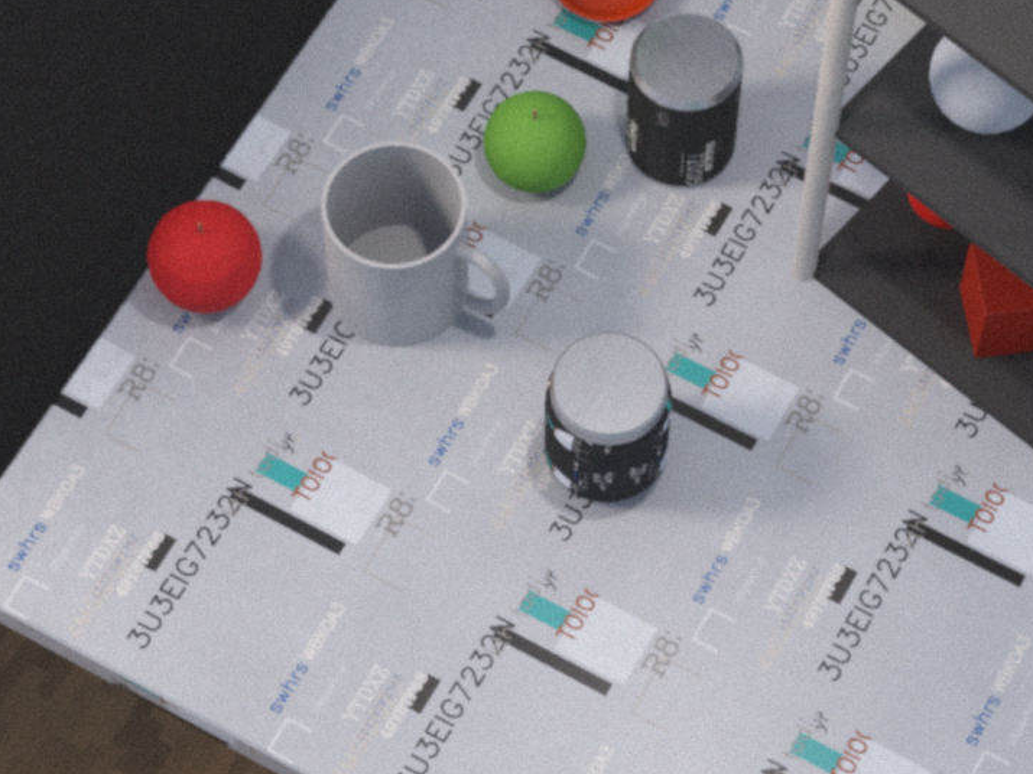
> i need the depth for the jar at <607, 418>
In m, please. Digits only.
2.23
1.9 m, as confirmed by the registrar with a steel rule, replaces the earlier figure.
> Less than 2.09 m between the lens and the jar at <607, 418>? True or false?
True.
